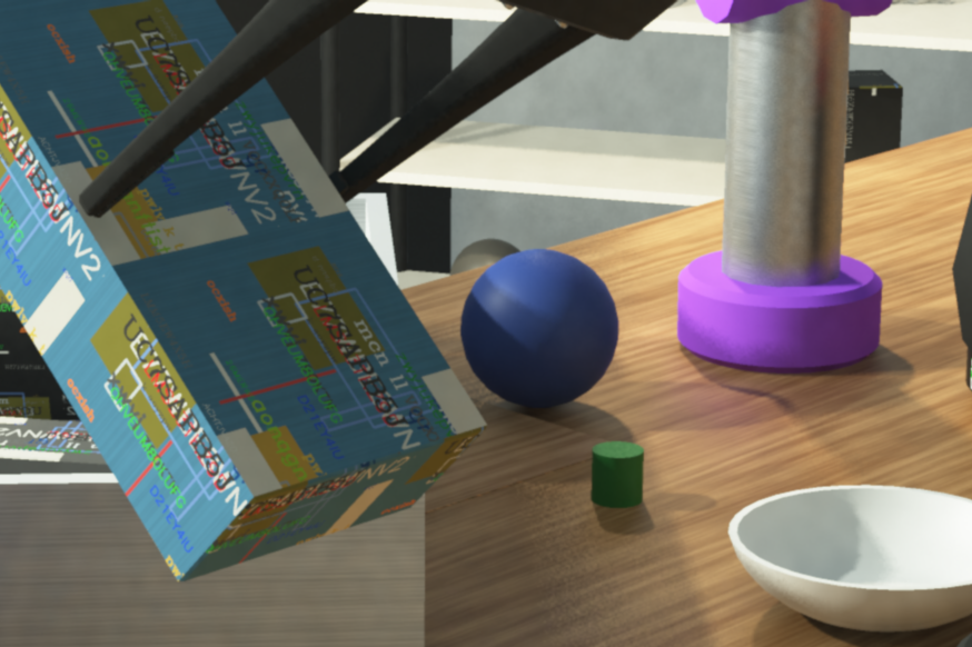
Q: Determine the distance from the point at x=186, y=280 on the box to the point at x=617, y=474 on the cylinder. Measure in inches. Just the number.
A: 18.7
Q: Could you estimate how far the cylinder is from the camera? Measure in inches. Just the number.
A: 52.2
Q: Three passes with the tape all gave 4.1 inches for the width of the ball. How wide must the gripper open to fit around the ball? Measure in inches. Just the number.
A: 4.1
